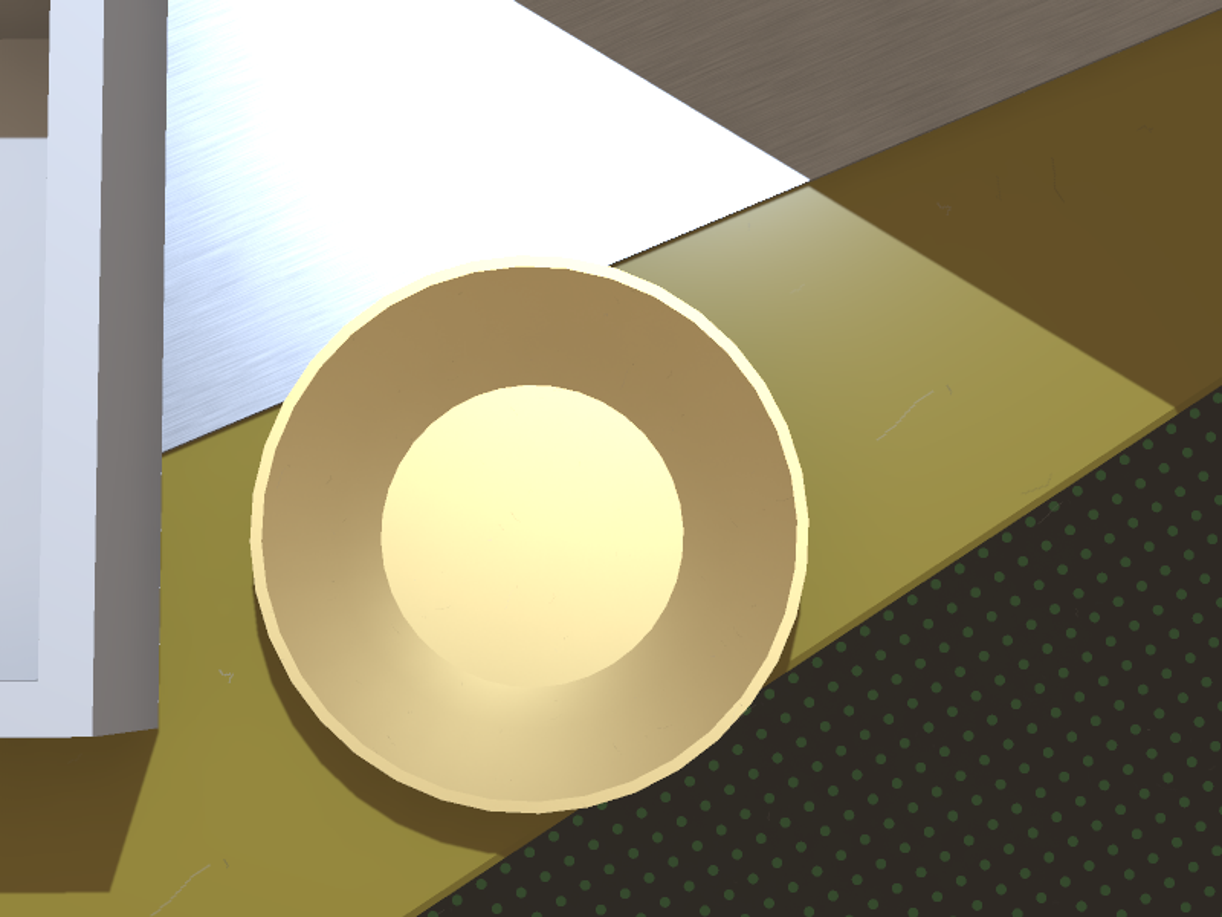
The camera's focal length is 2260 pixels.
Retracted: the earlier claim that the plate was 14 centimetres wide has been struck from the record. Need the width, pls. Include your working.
Distance from the camera ≈ 58.7 cm
Endpoints: (251, 534), (807, 534)
Apparent span = 807 - 251 = 556 px
Actual span = distance from the camera · apparent span / focal length = 58.7 · 556 / 2260 = 14.4 cm
